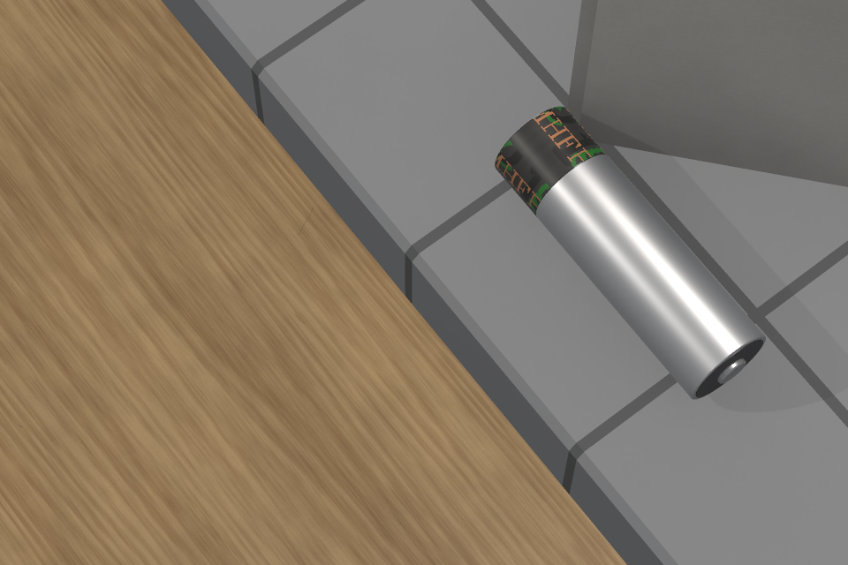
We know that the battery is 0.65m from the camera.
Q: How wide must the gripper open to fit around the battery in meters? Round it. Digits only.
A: 0.03
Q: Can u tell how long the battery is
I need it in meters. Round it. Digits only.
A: 0.09
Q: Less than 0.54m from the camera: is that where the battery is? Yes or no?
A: No
